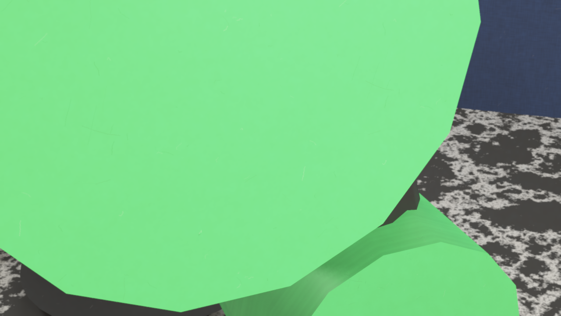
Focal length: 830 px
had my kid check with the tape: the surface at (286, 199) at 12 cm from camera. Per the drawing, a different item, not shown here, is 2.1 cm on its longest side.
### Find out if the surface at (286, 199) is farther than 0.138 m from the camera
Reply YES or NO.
NO

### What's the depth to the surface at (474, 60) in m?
0.894 m.

